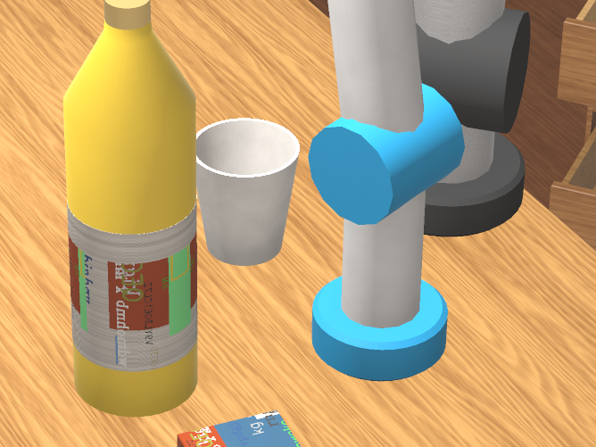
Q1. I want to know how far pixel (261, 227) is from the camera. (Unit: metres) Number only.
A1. 2

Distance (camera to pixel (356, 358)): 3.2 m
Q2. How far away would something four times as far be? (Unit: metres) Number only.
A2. 12.8

